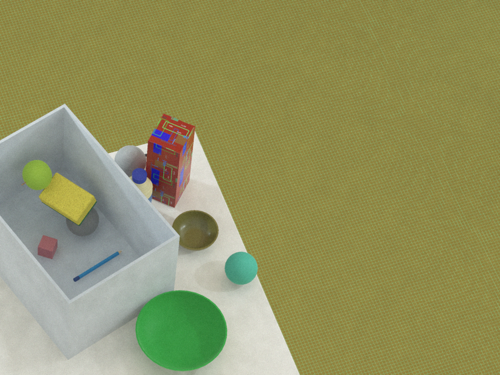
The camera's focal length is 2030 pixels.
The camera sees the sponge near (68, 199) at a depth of 13.3 feet.
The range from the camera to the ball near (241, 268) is 13.3 feet.
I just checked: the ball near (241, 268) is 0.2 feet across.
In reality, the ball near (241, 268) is 0.2 feet wide.
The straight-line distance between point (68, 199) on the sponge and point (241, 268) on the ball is 1.1 feet.
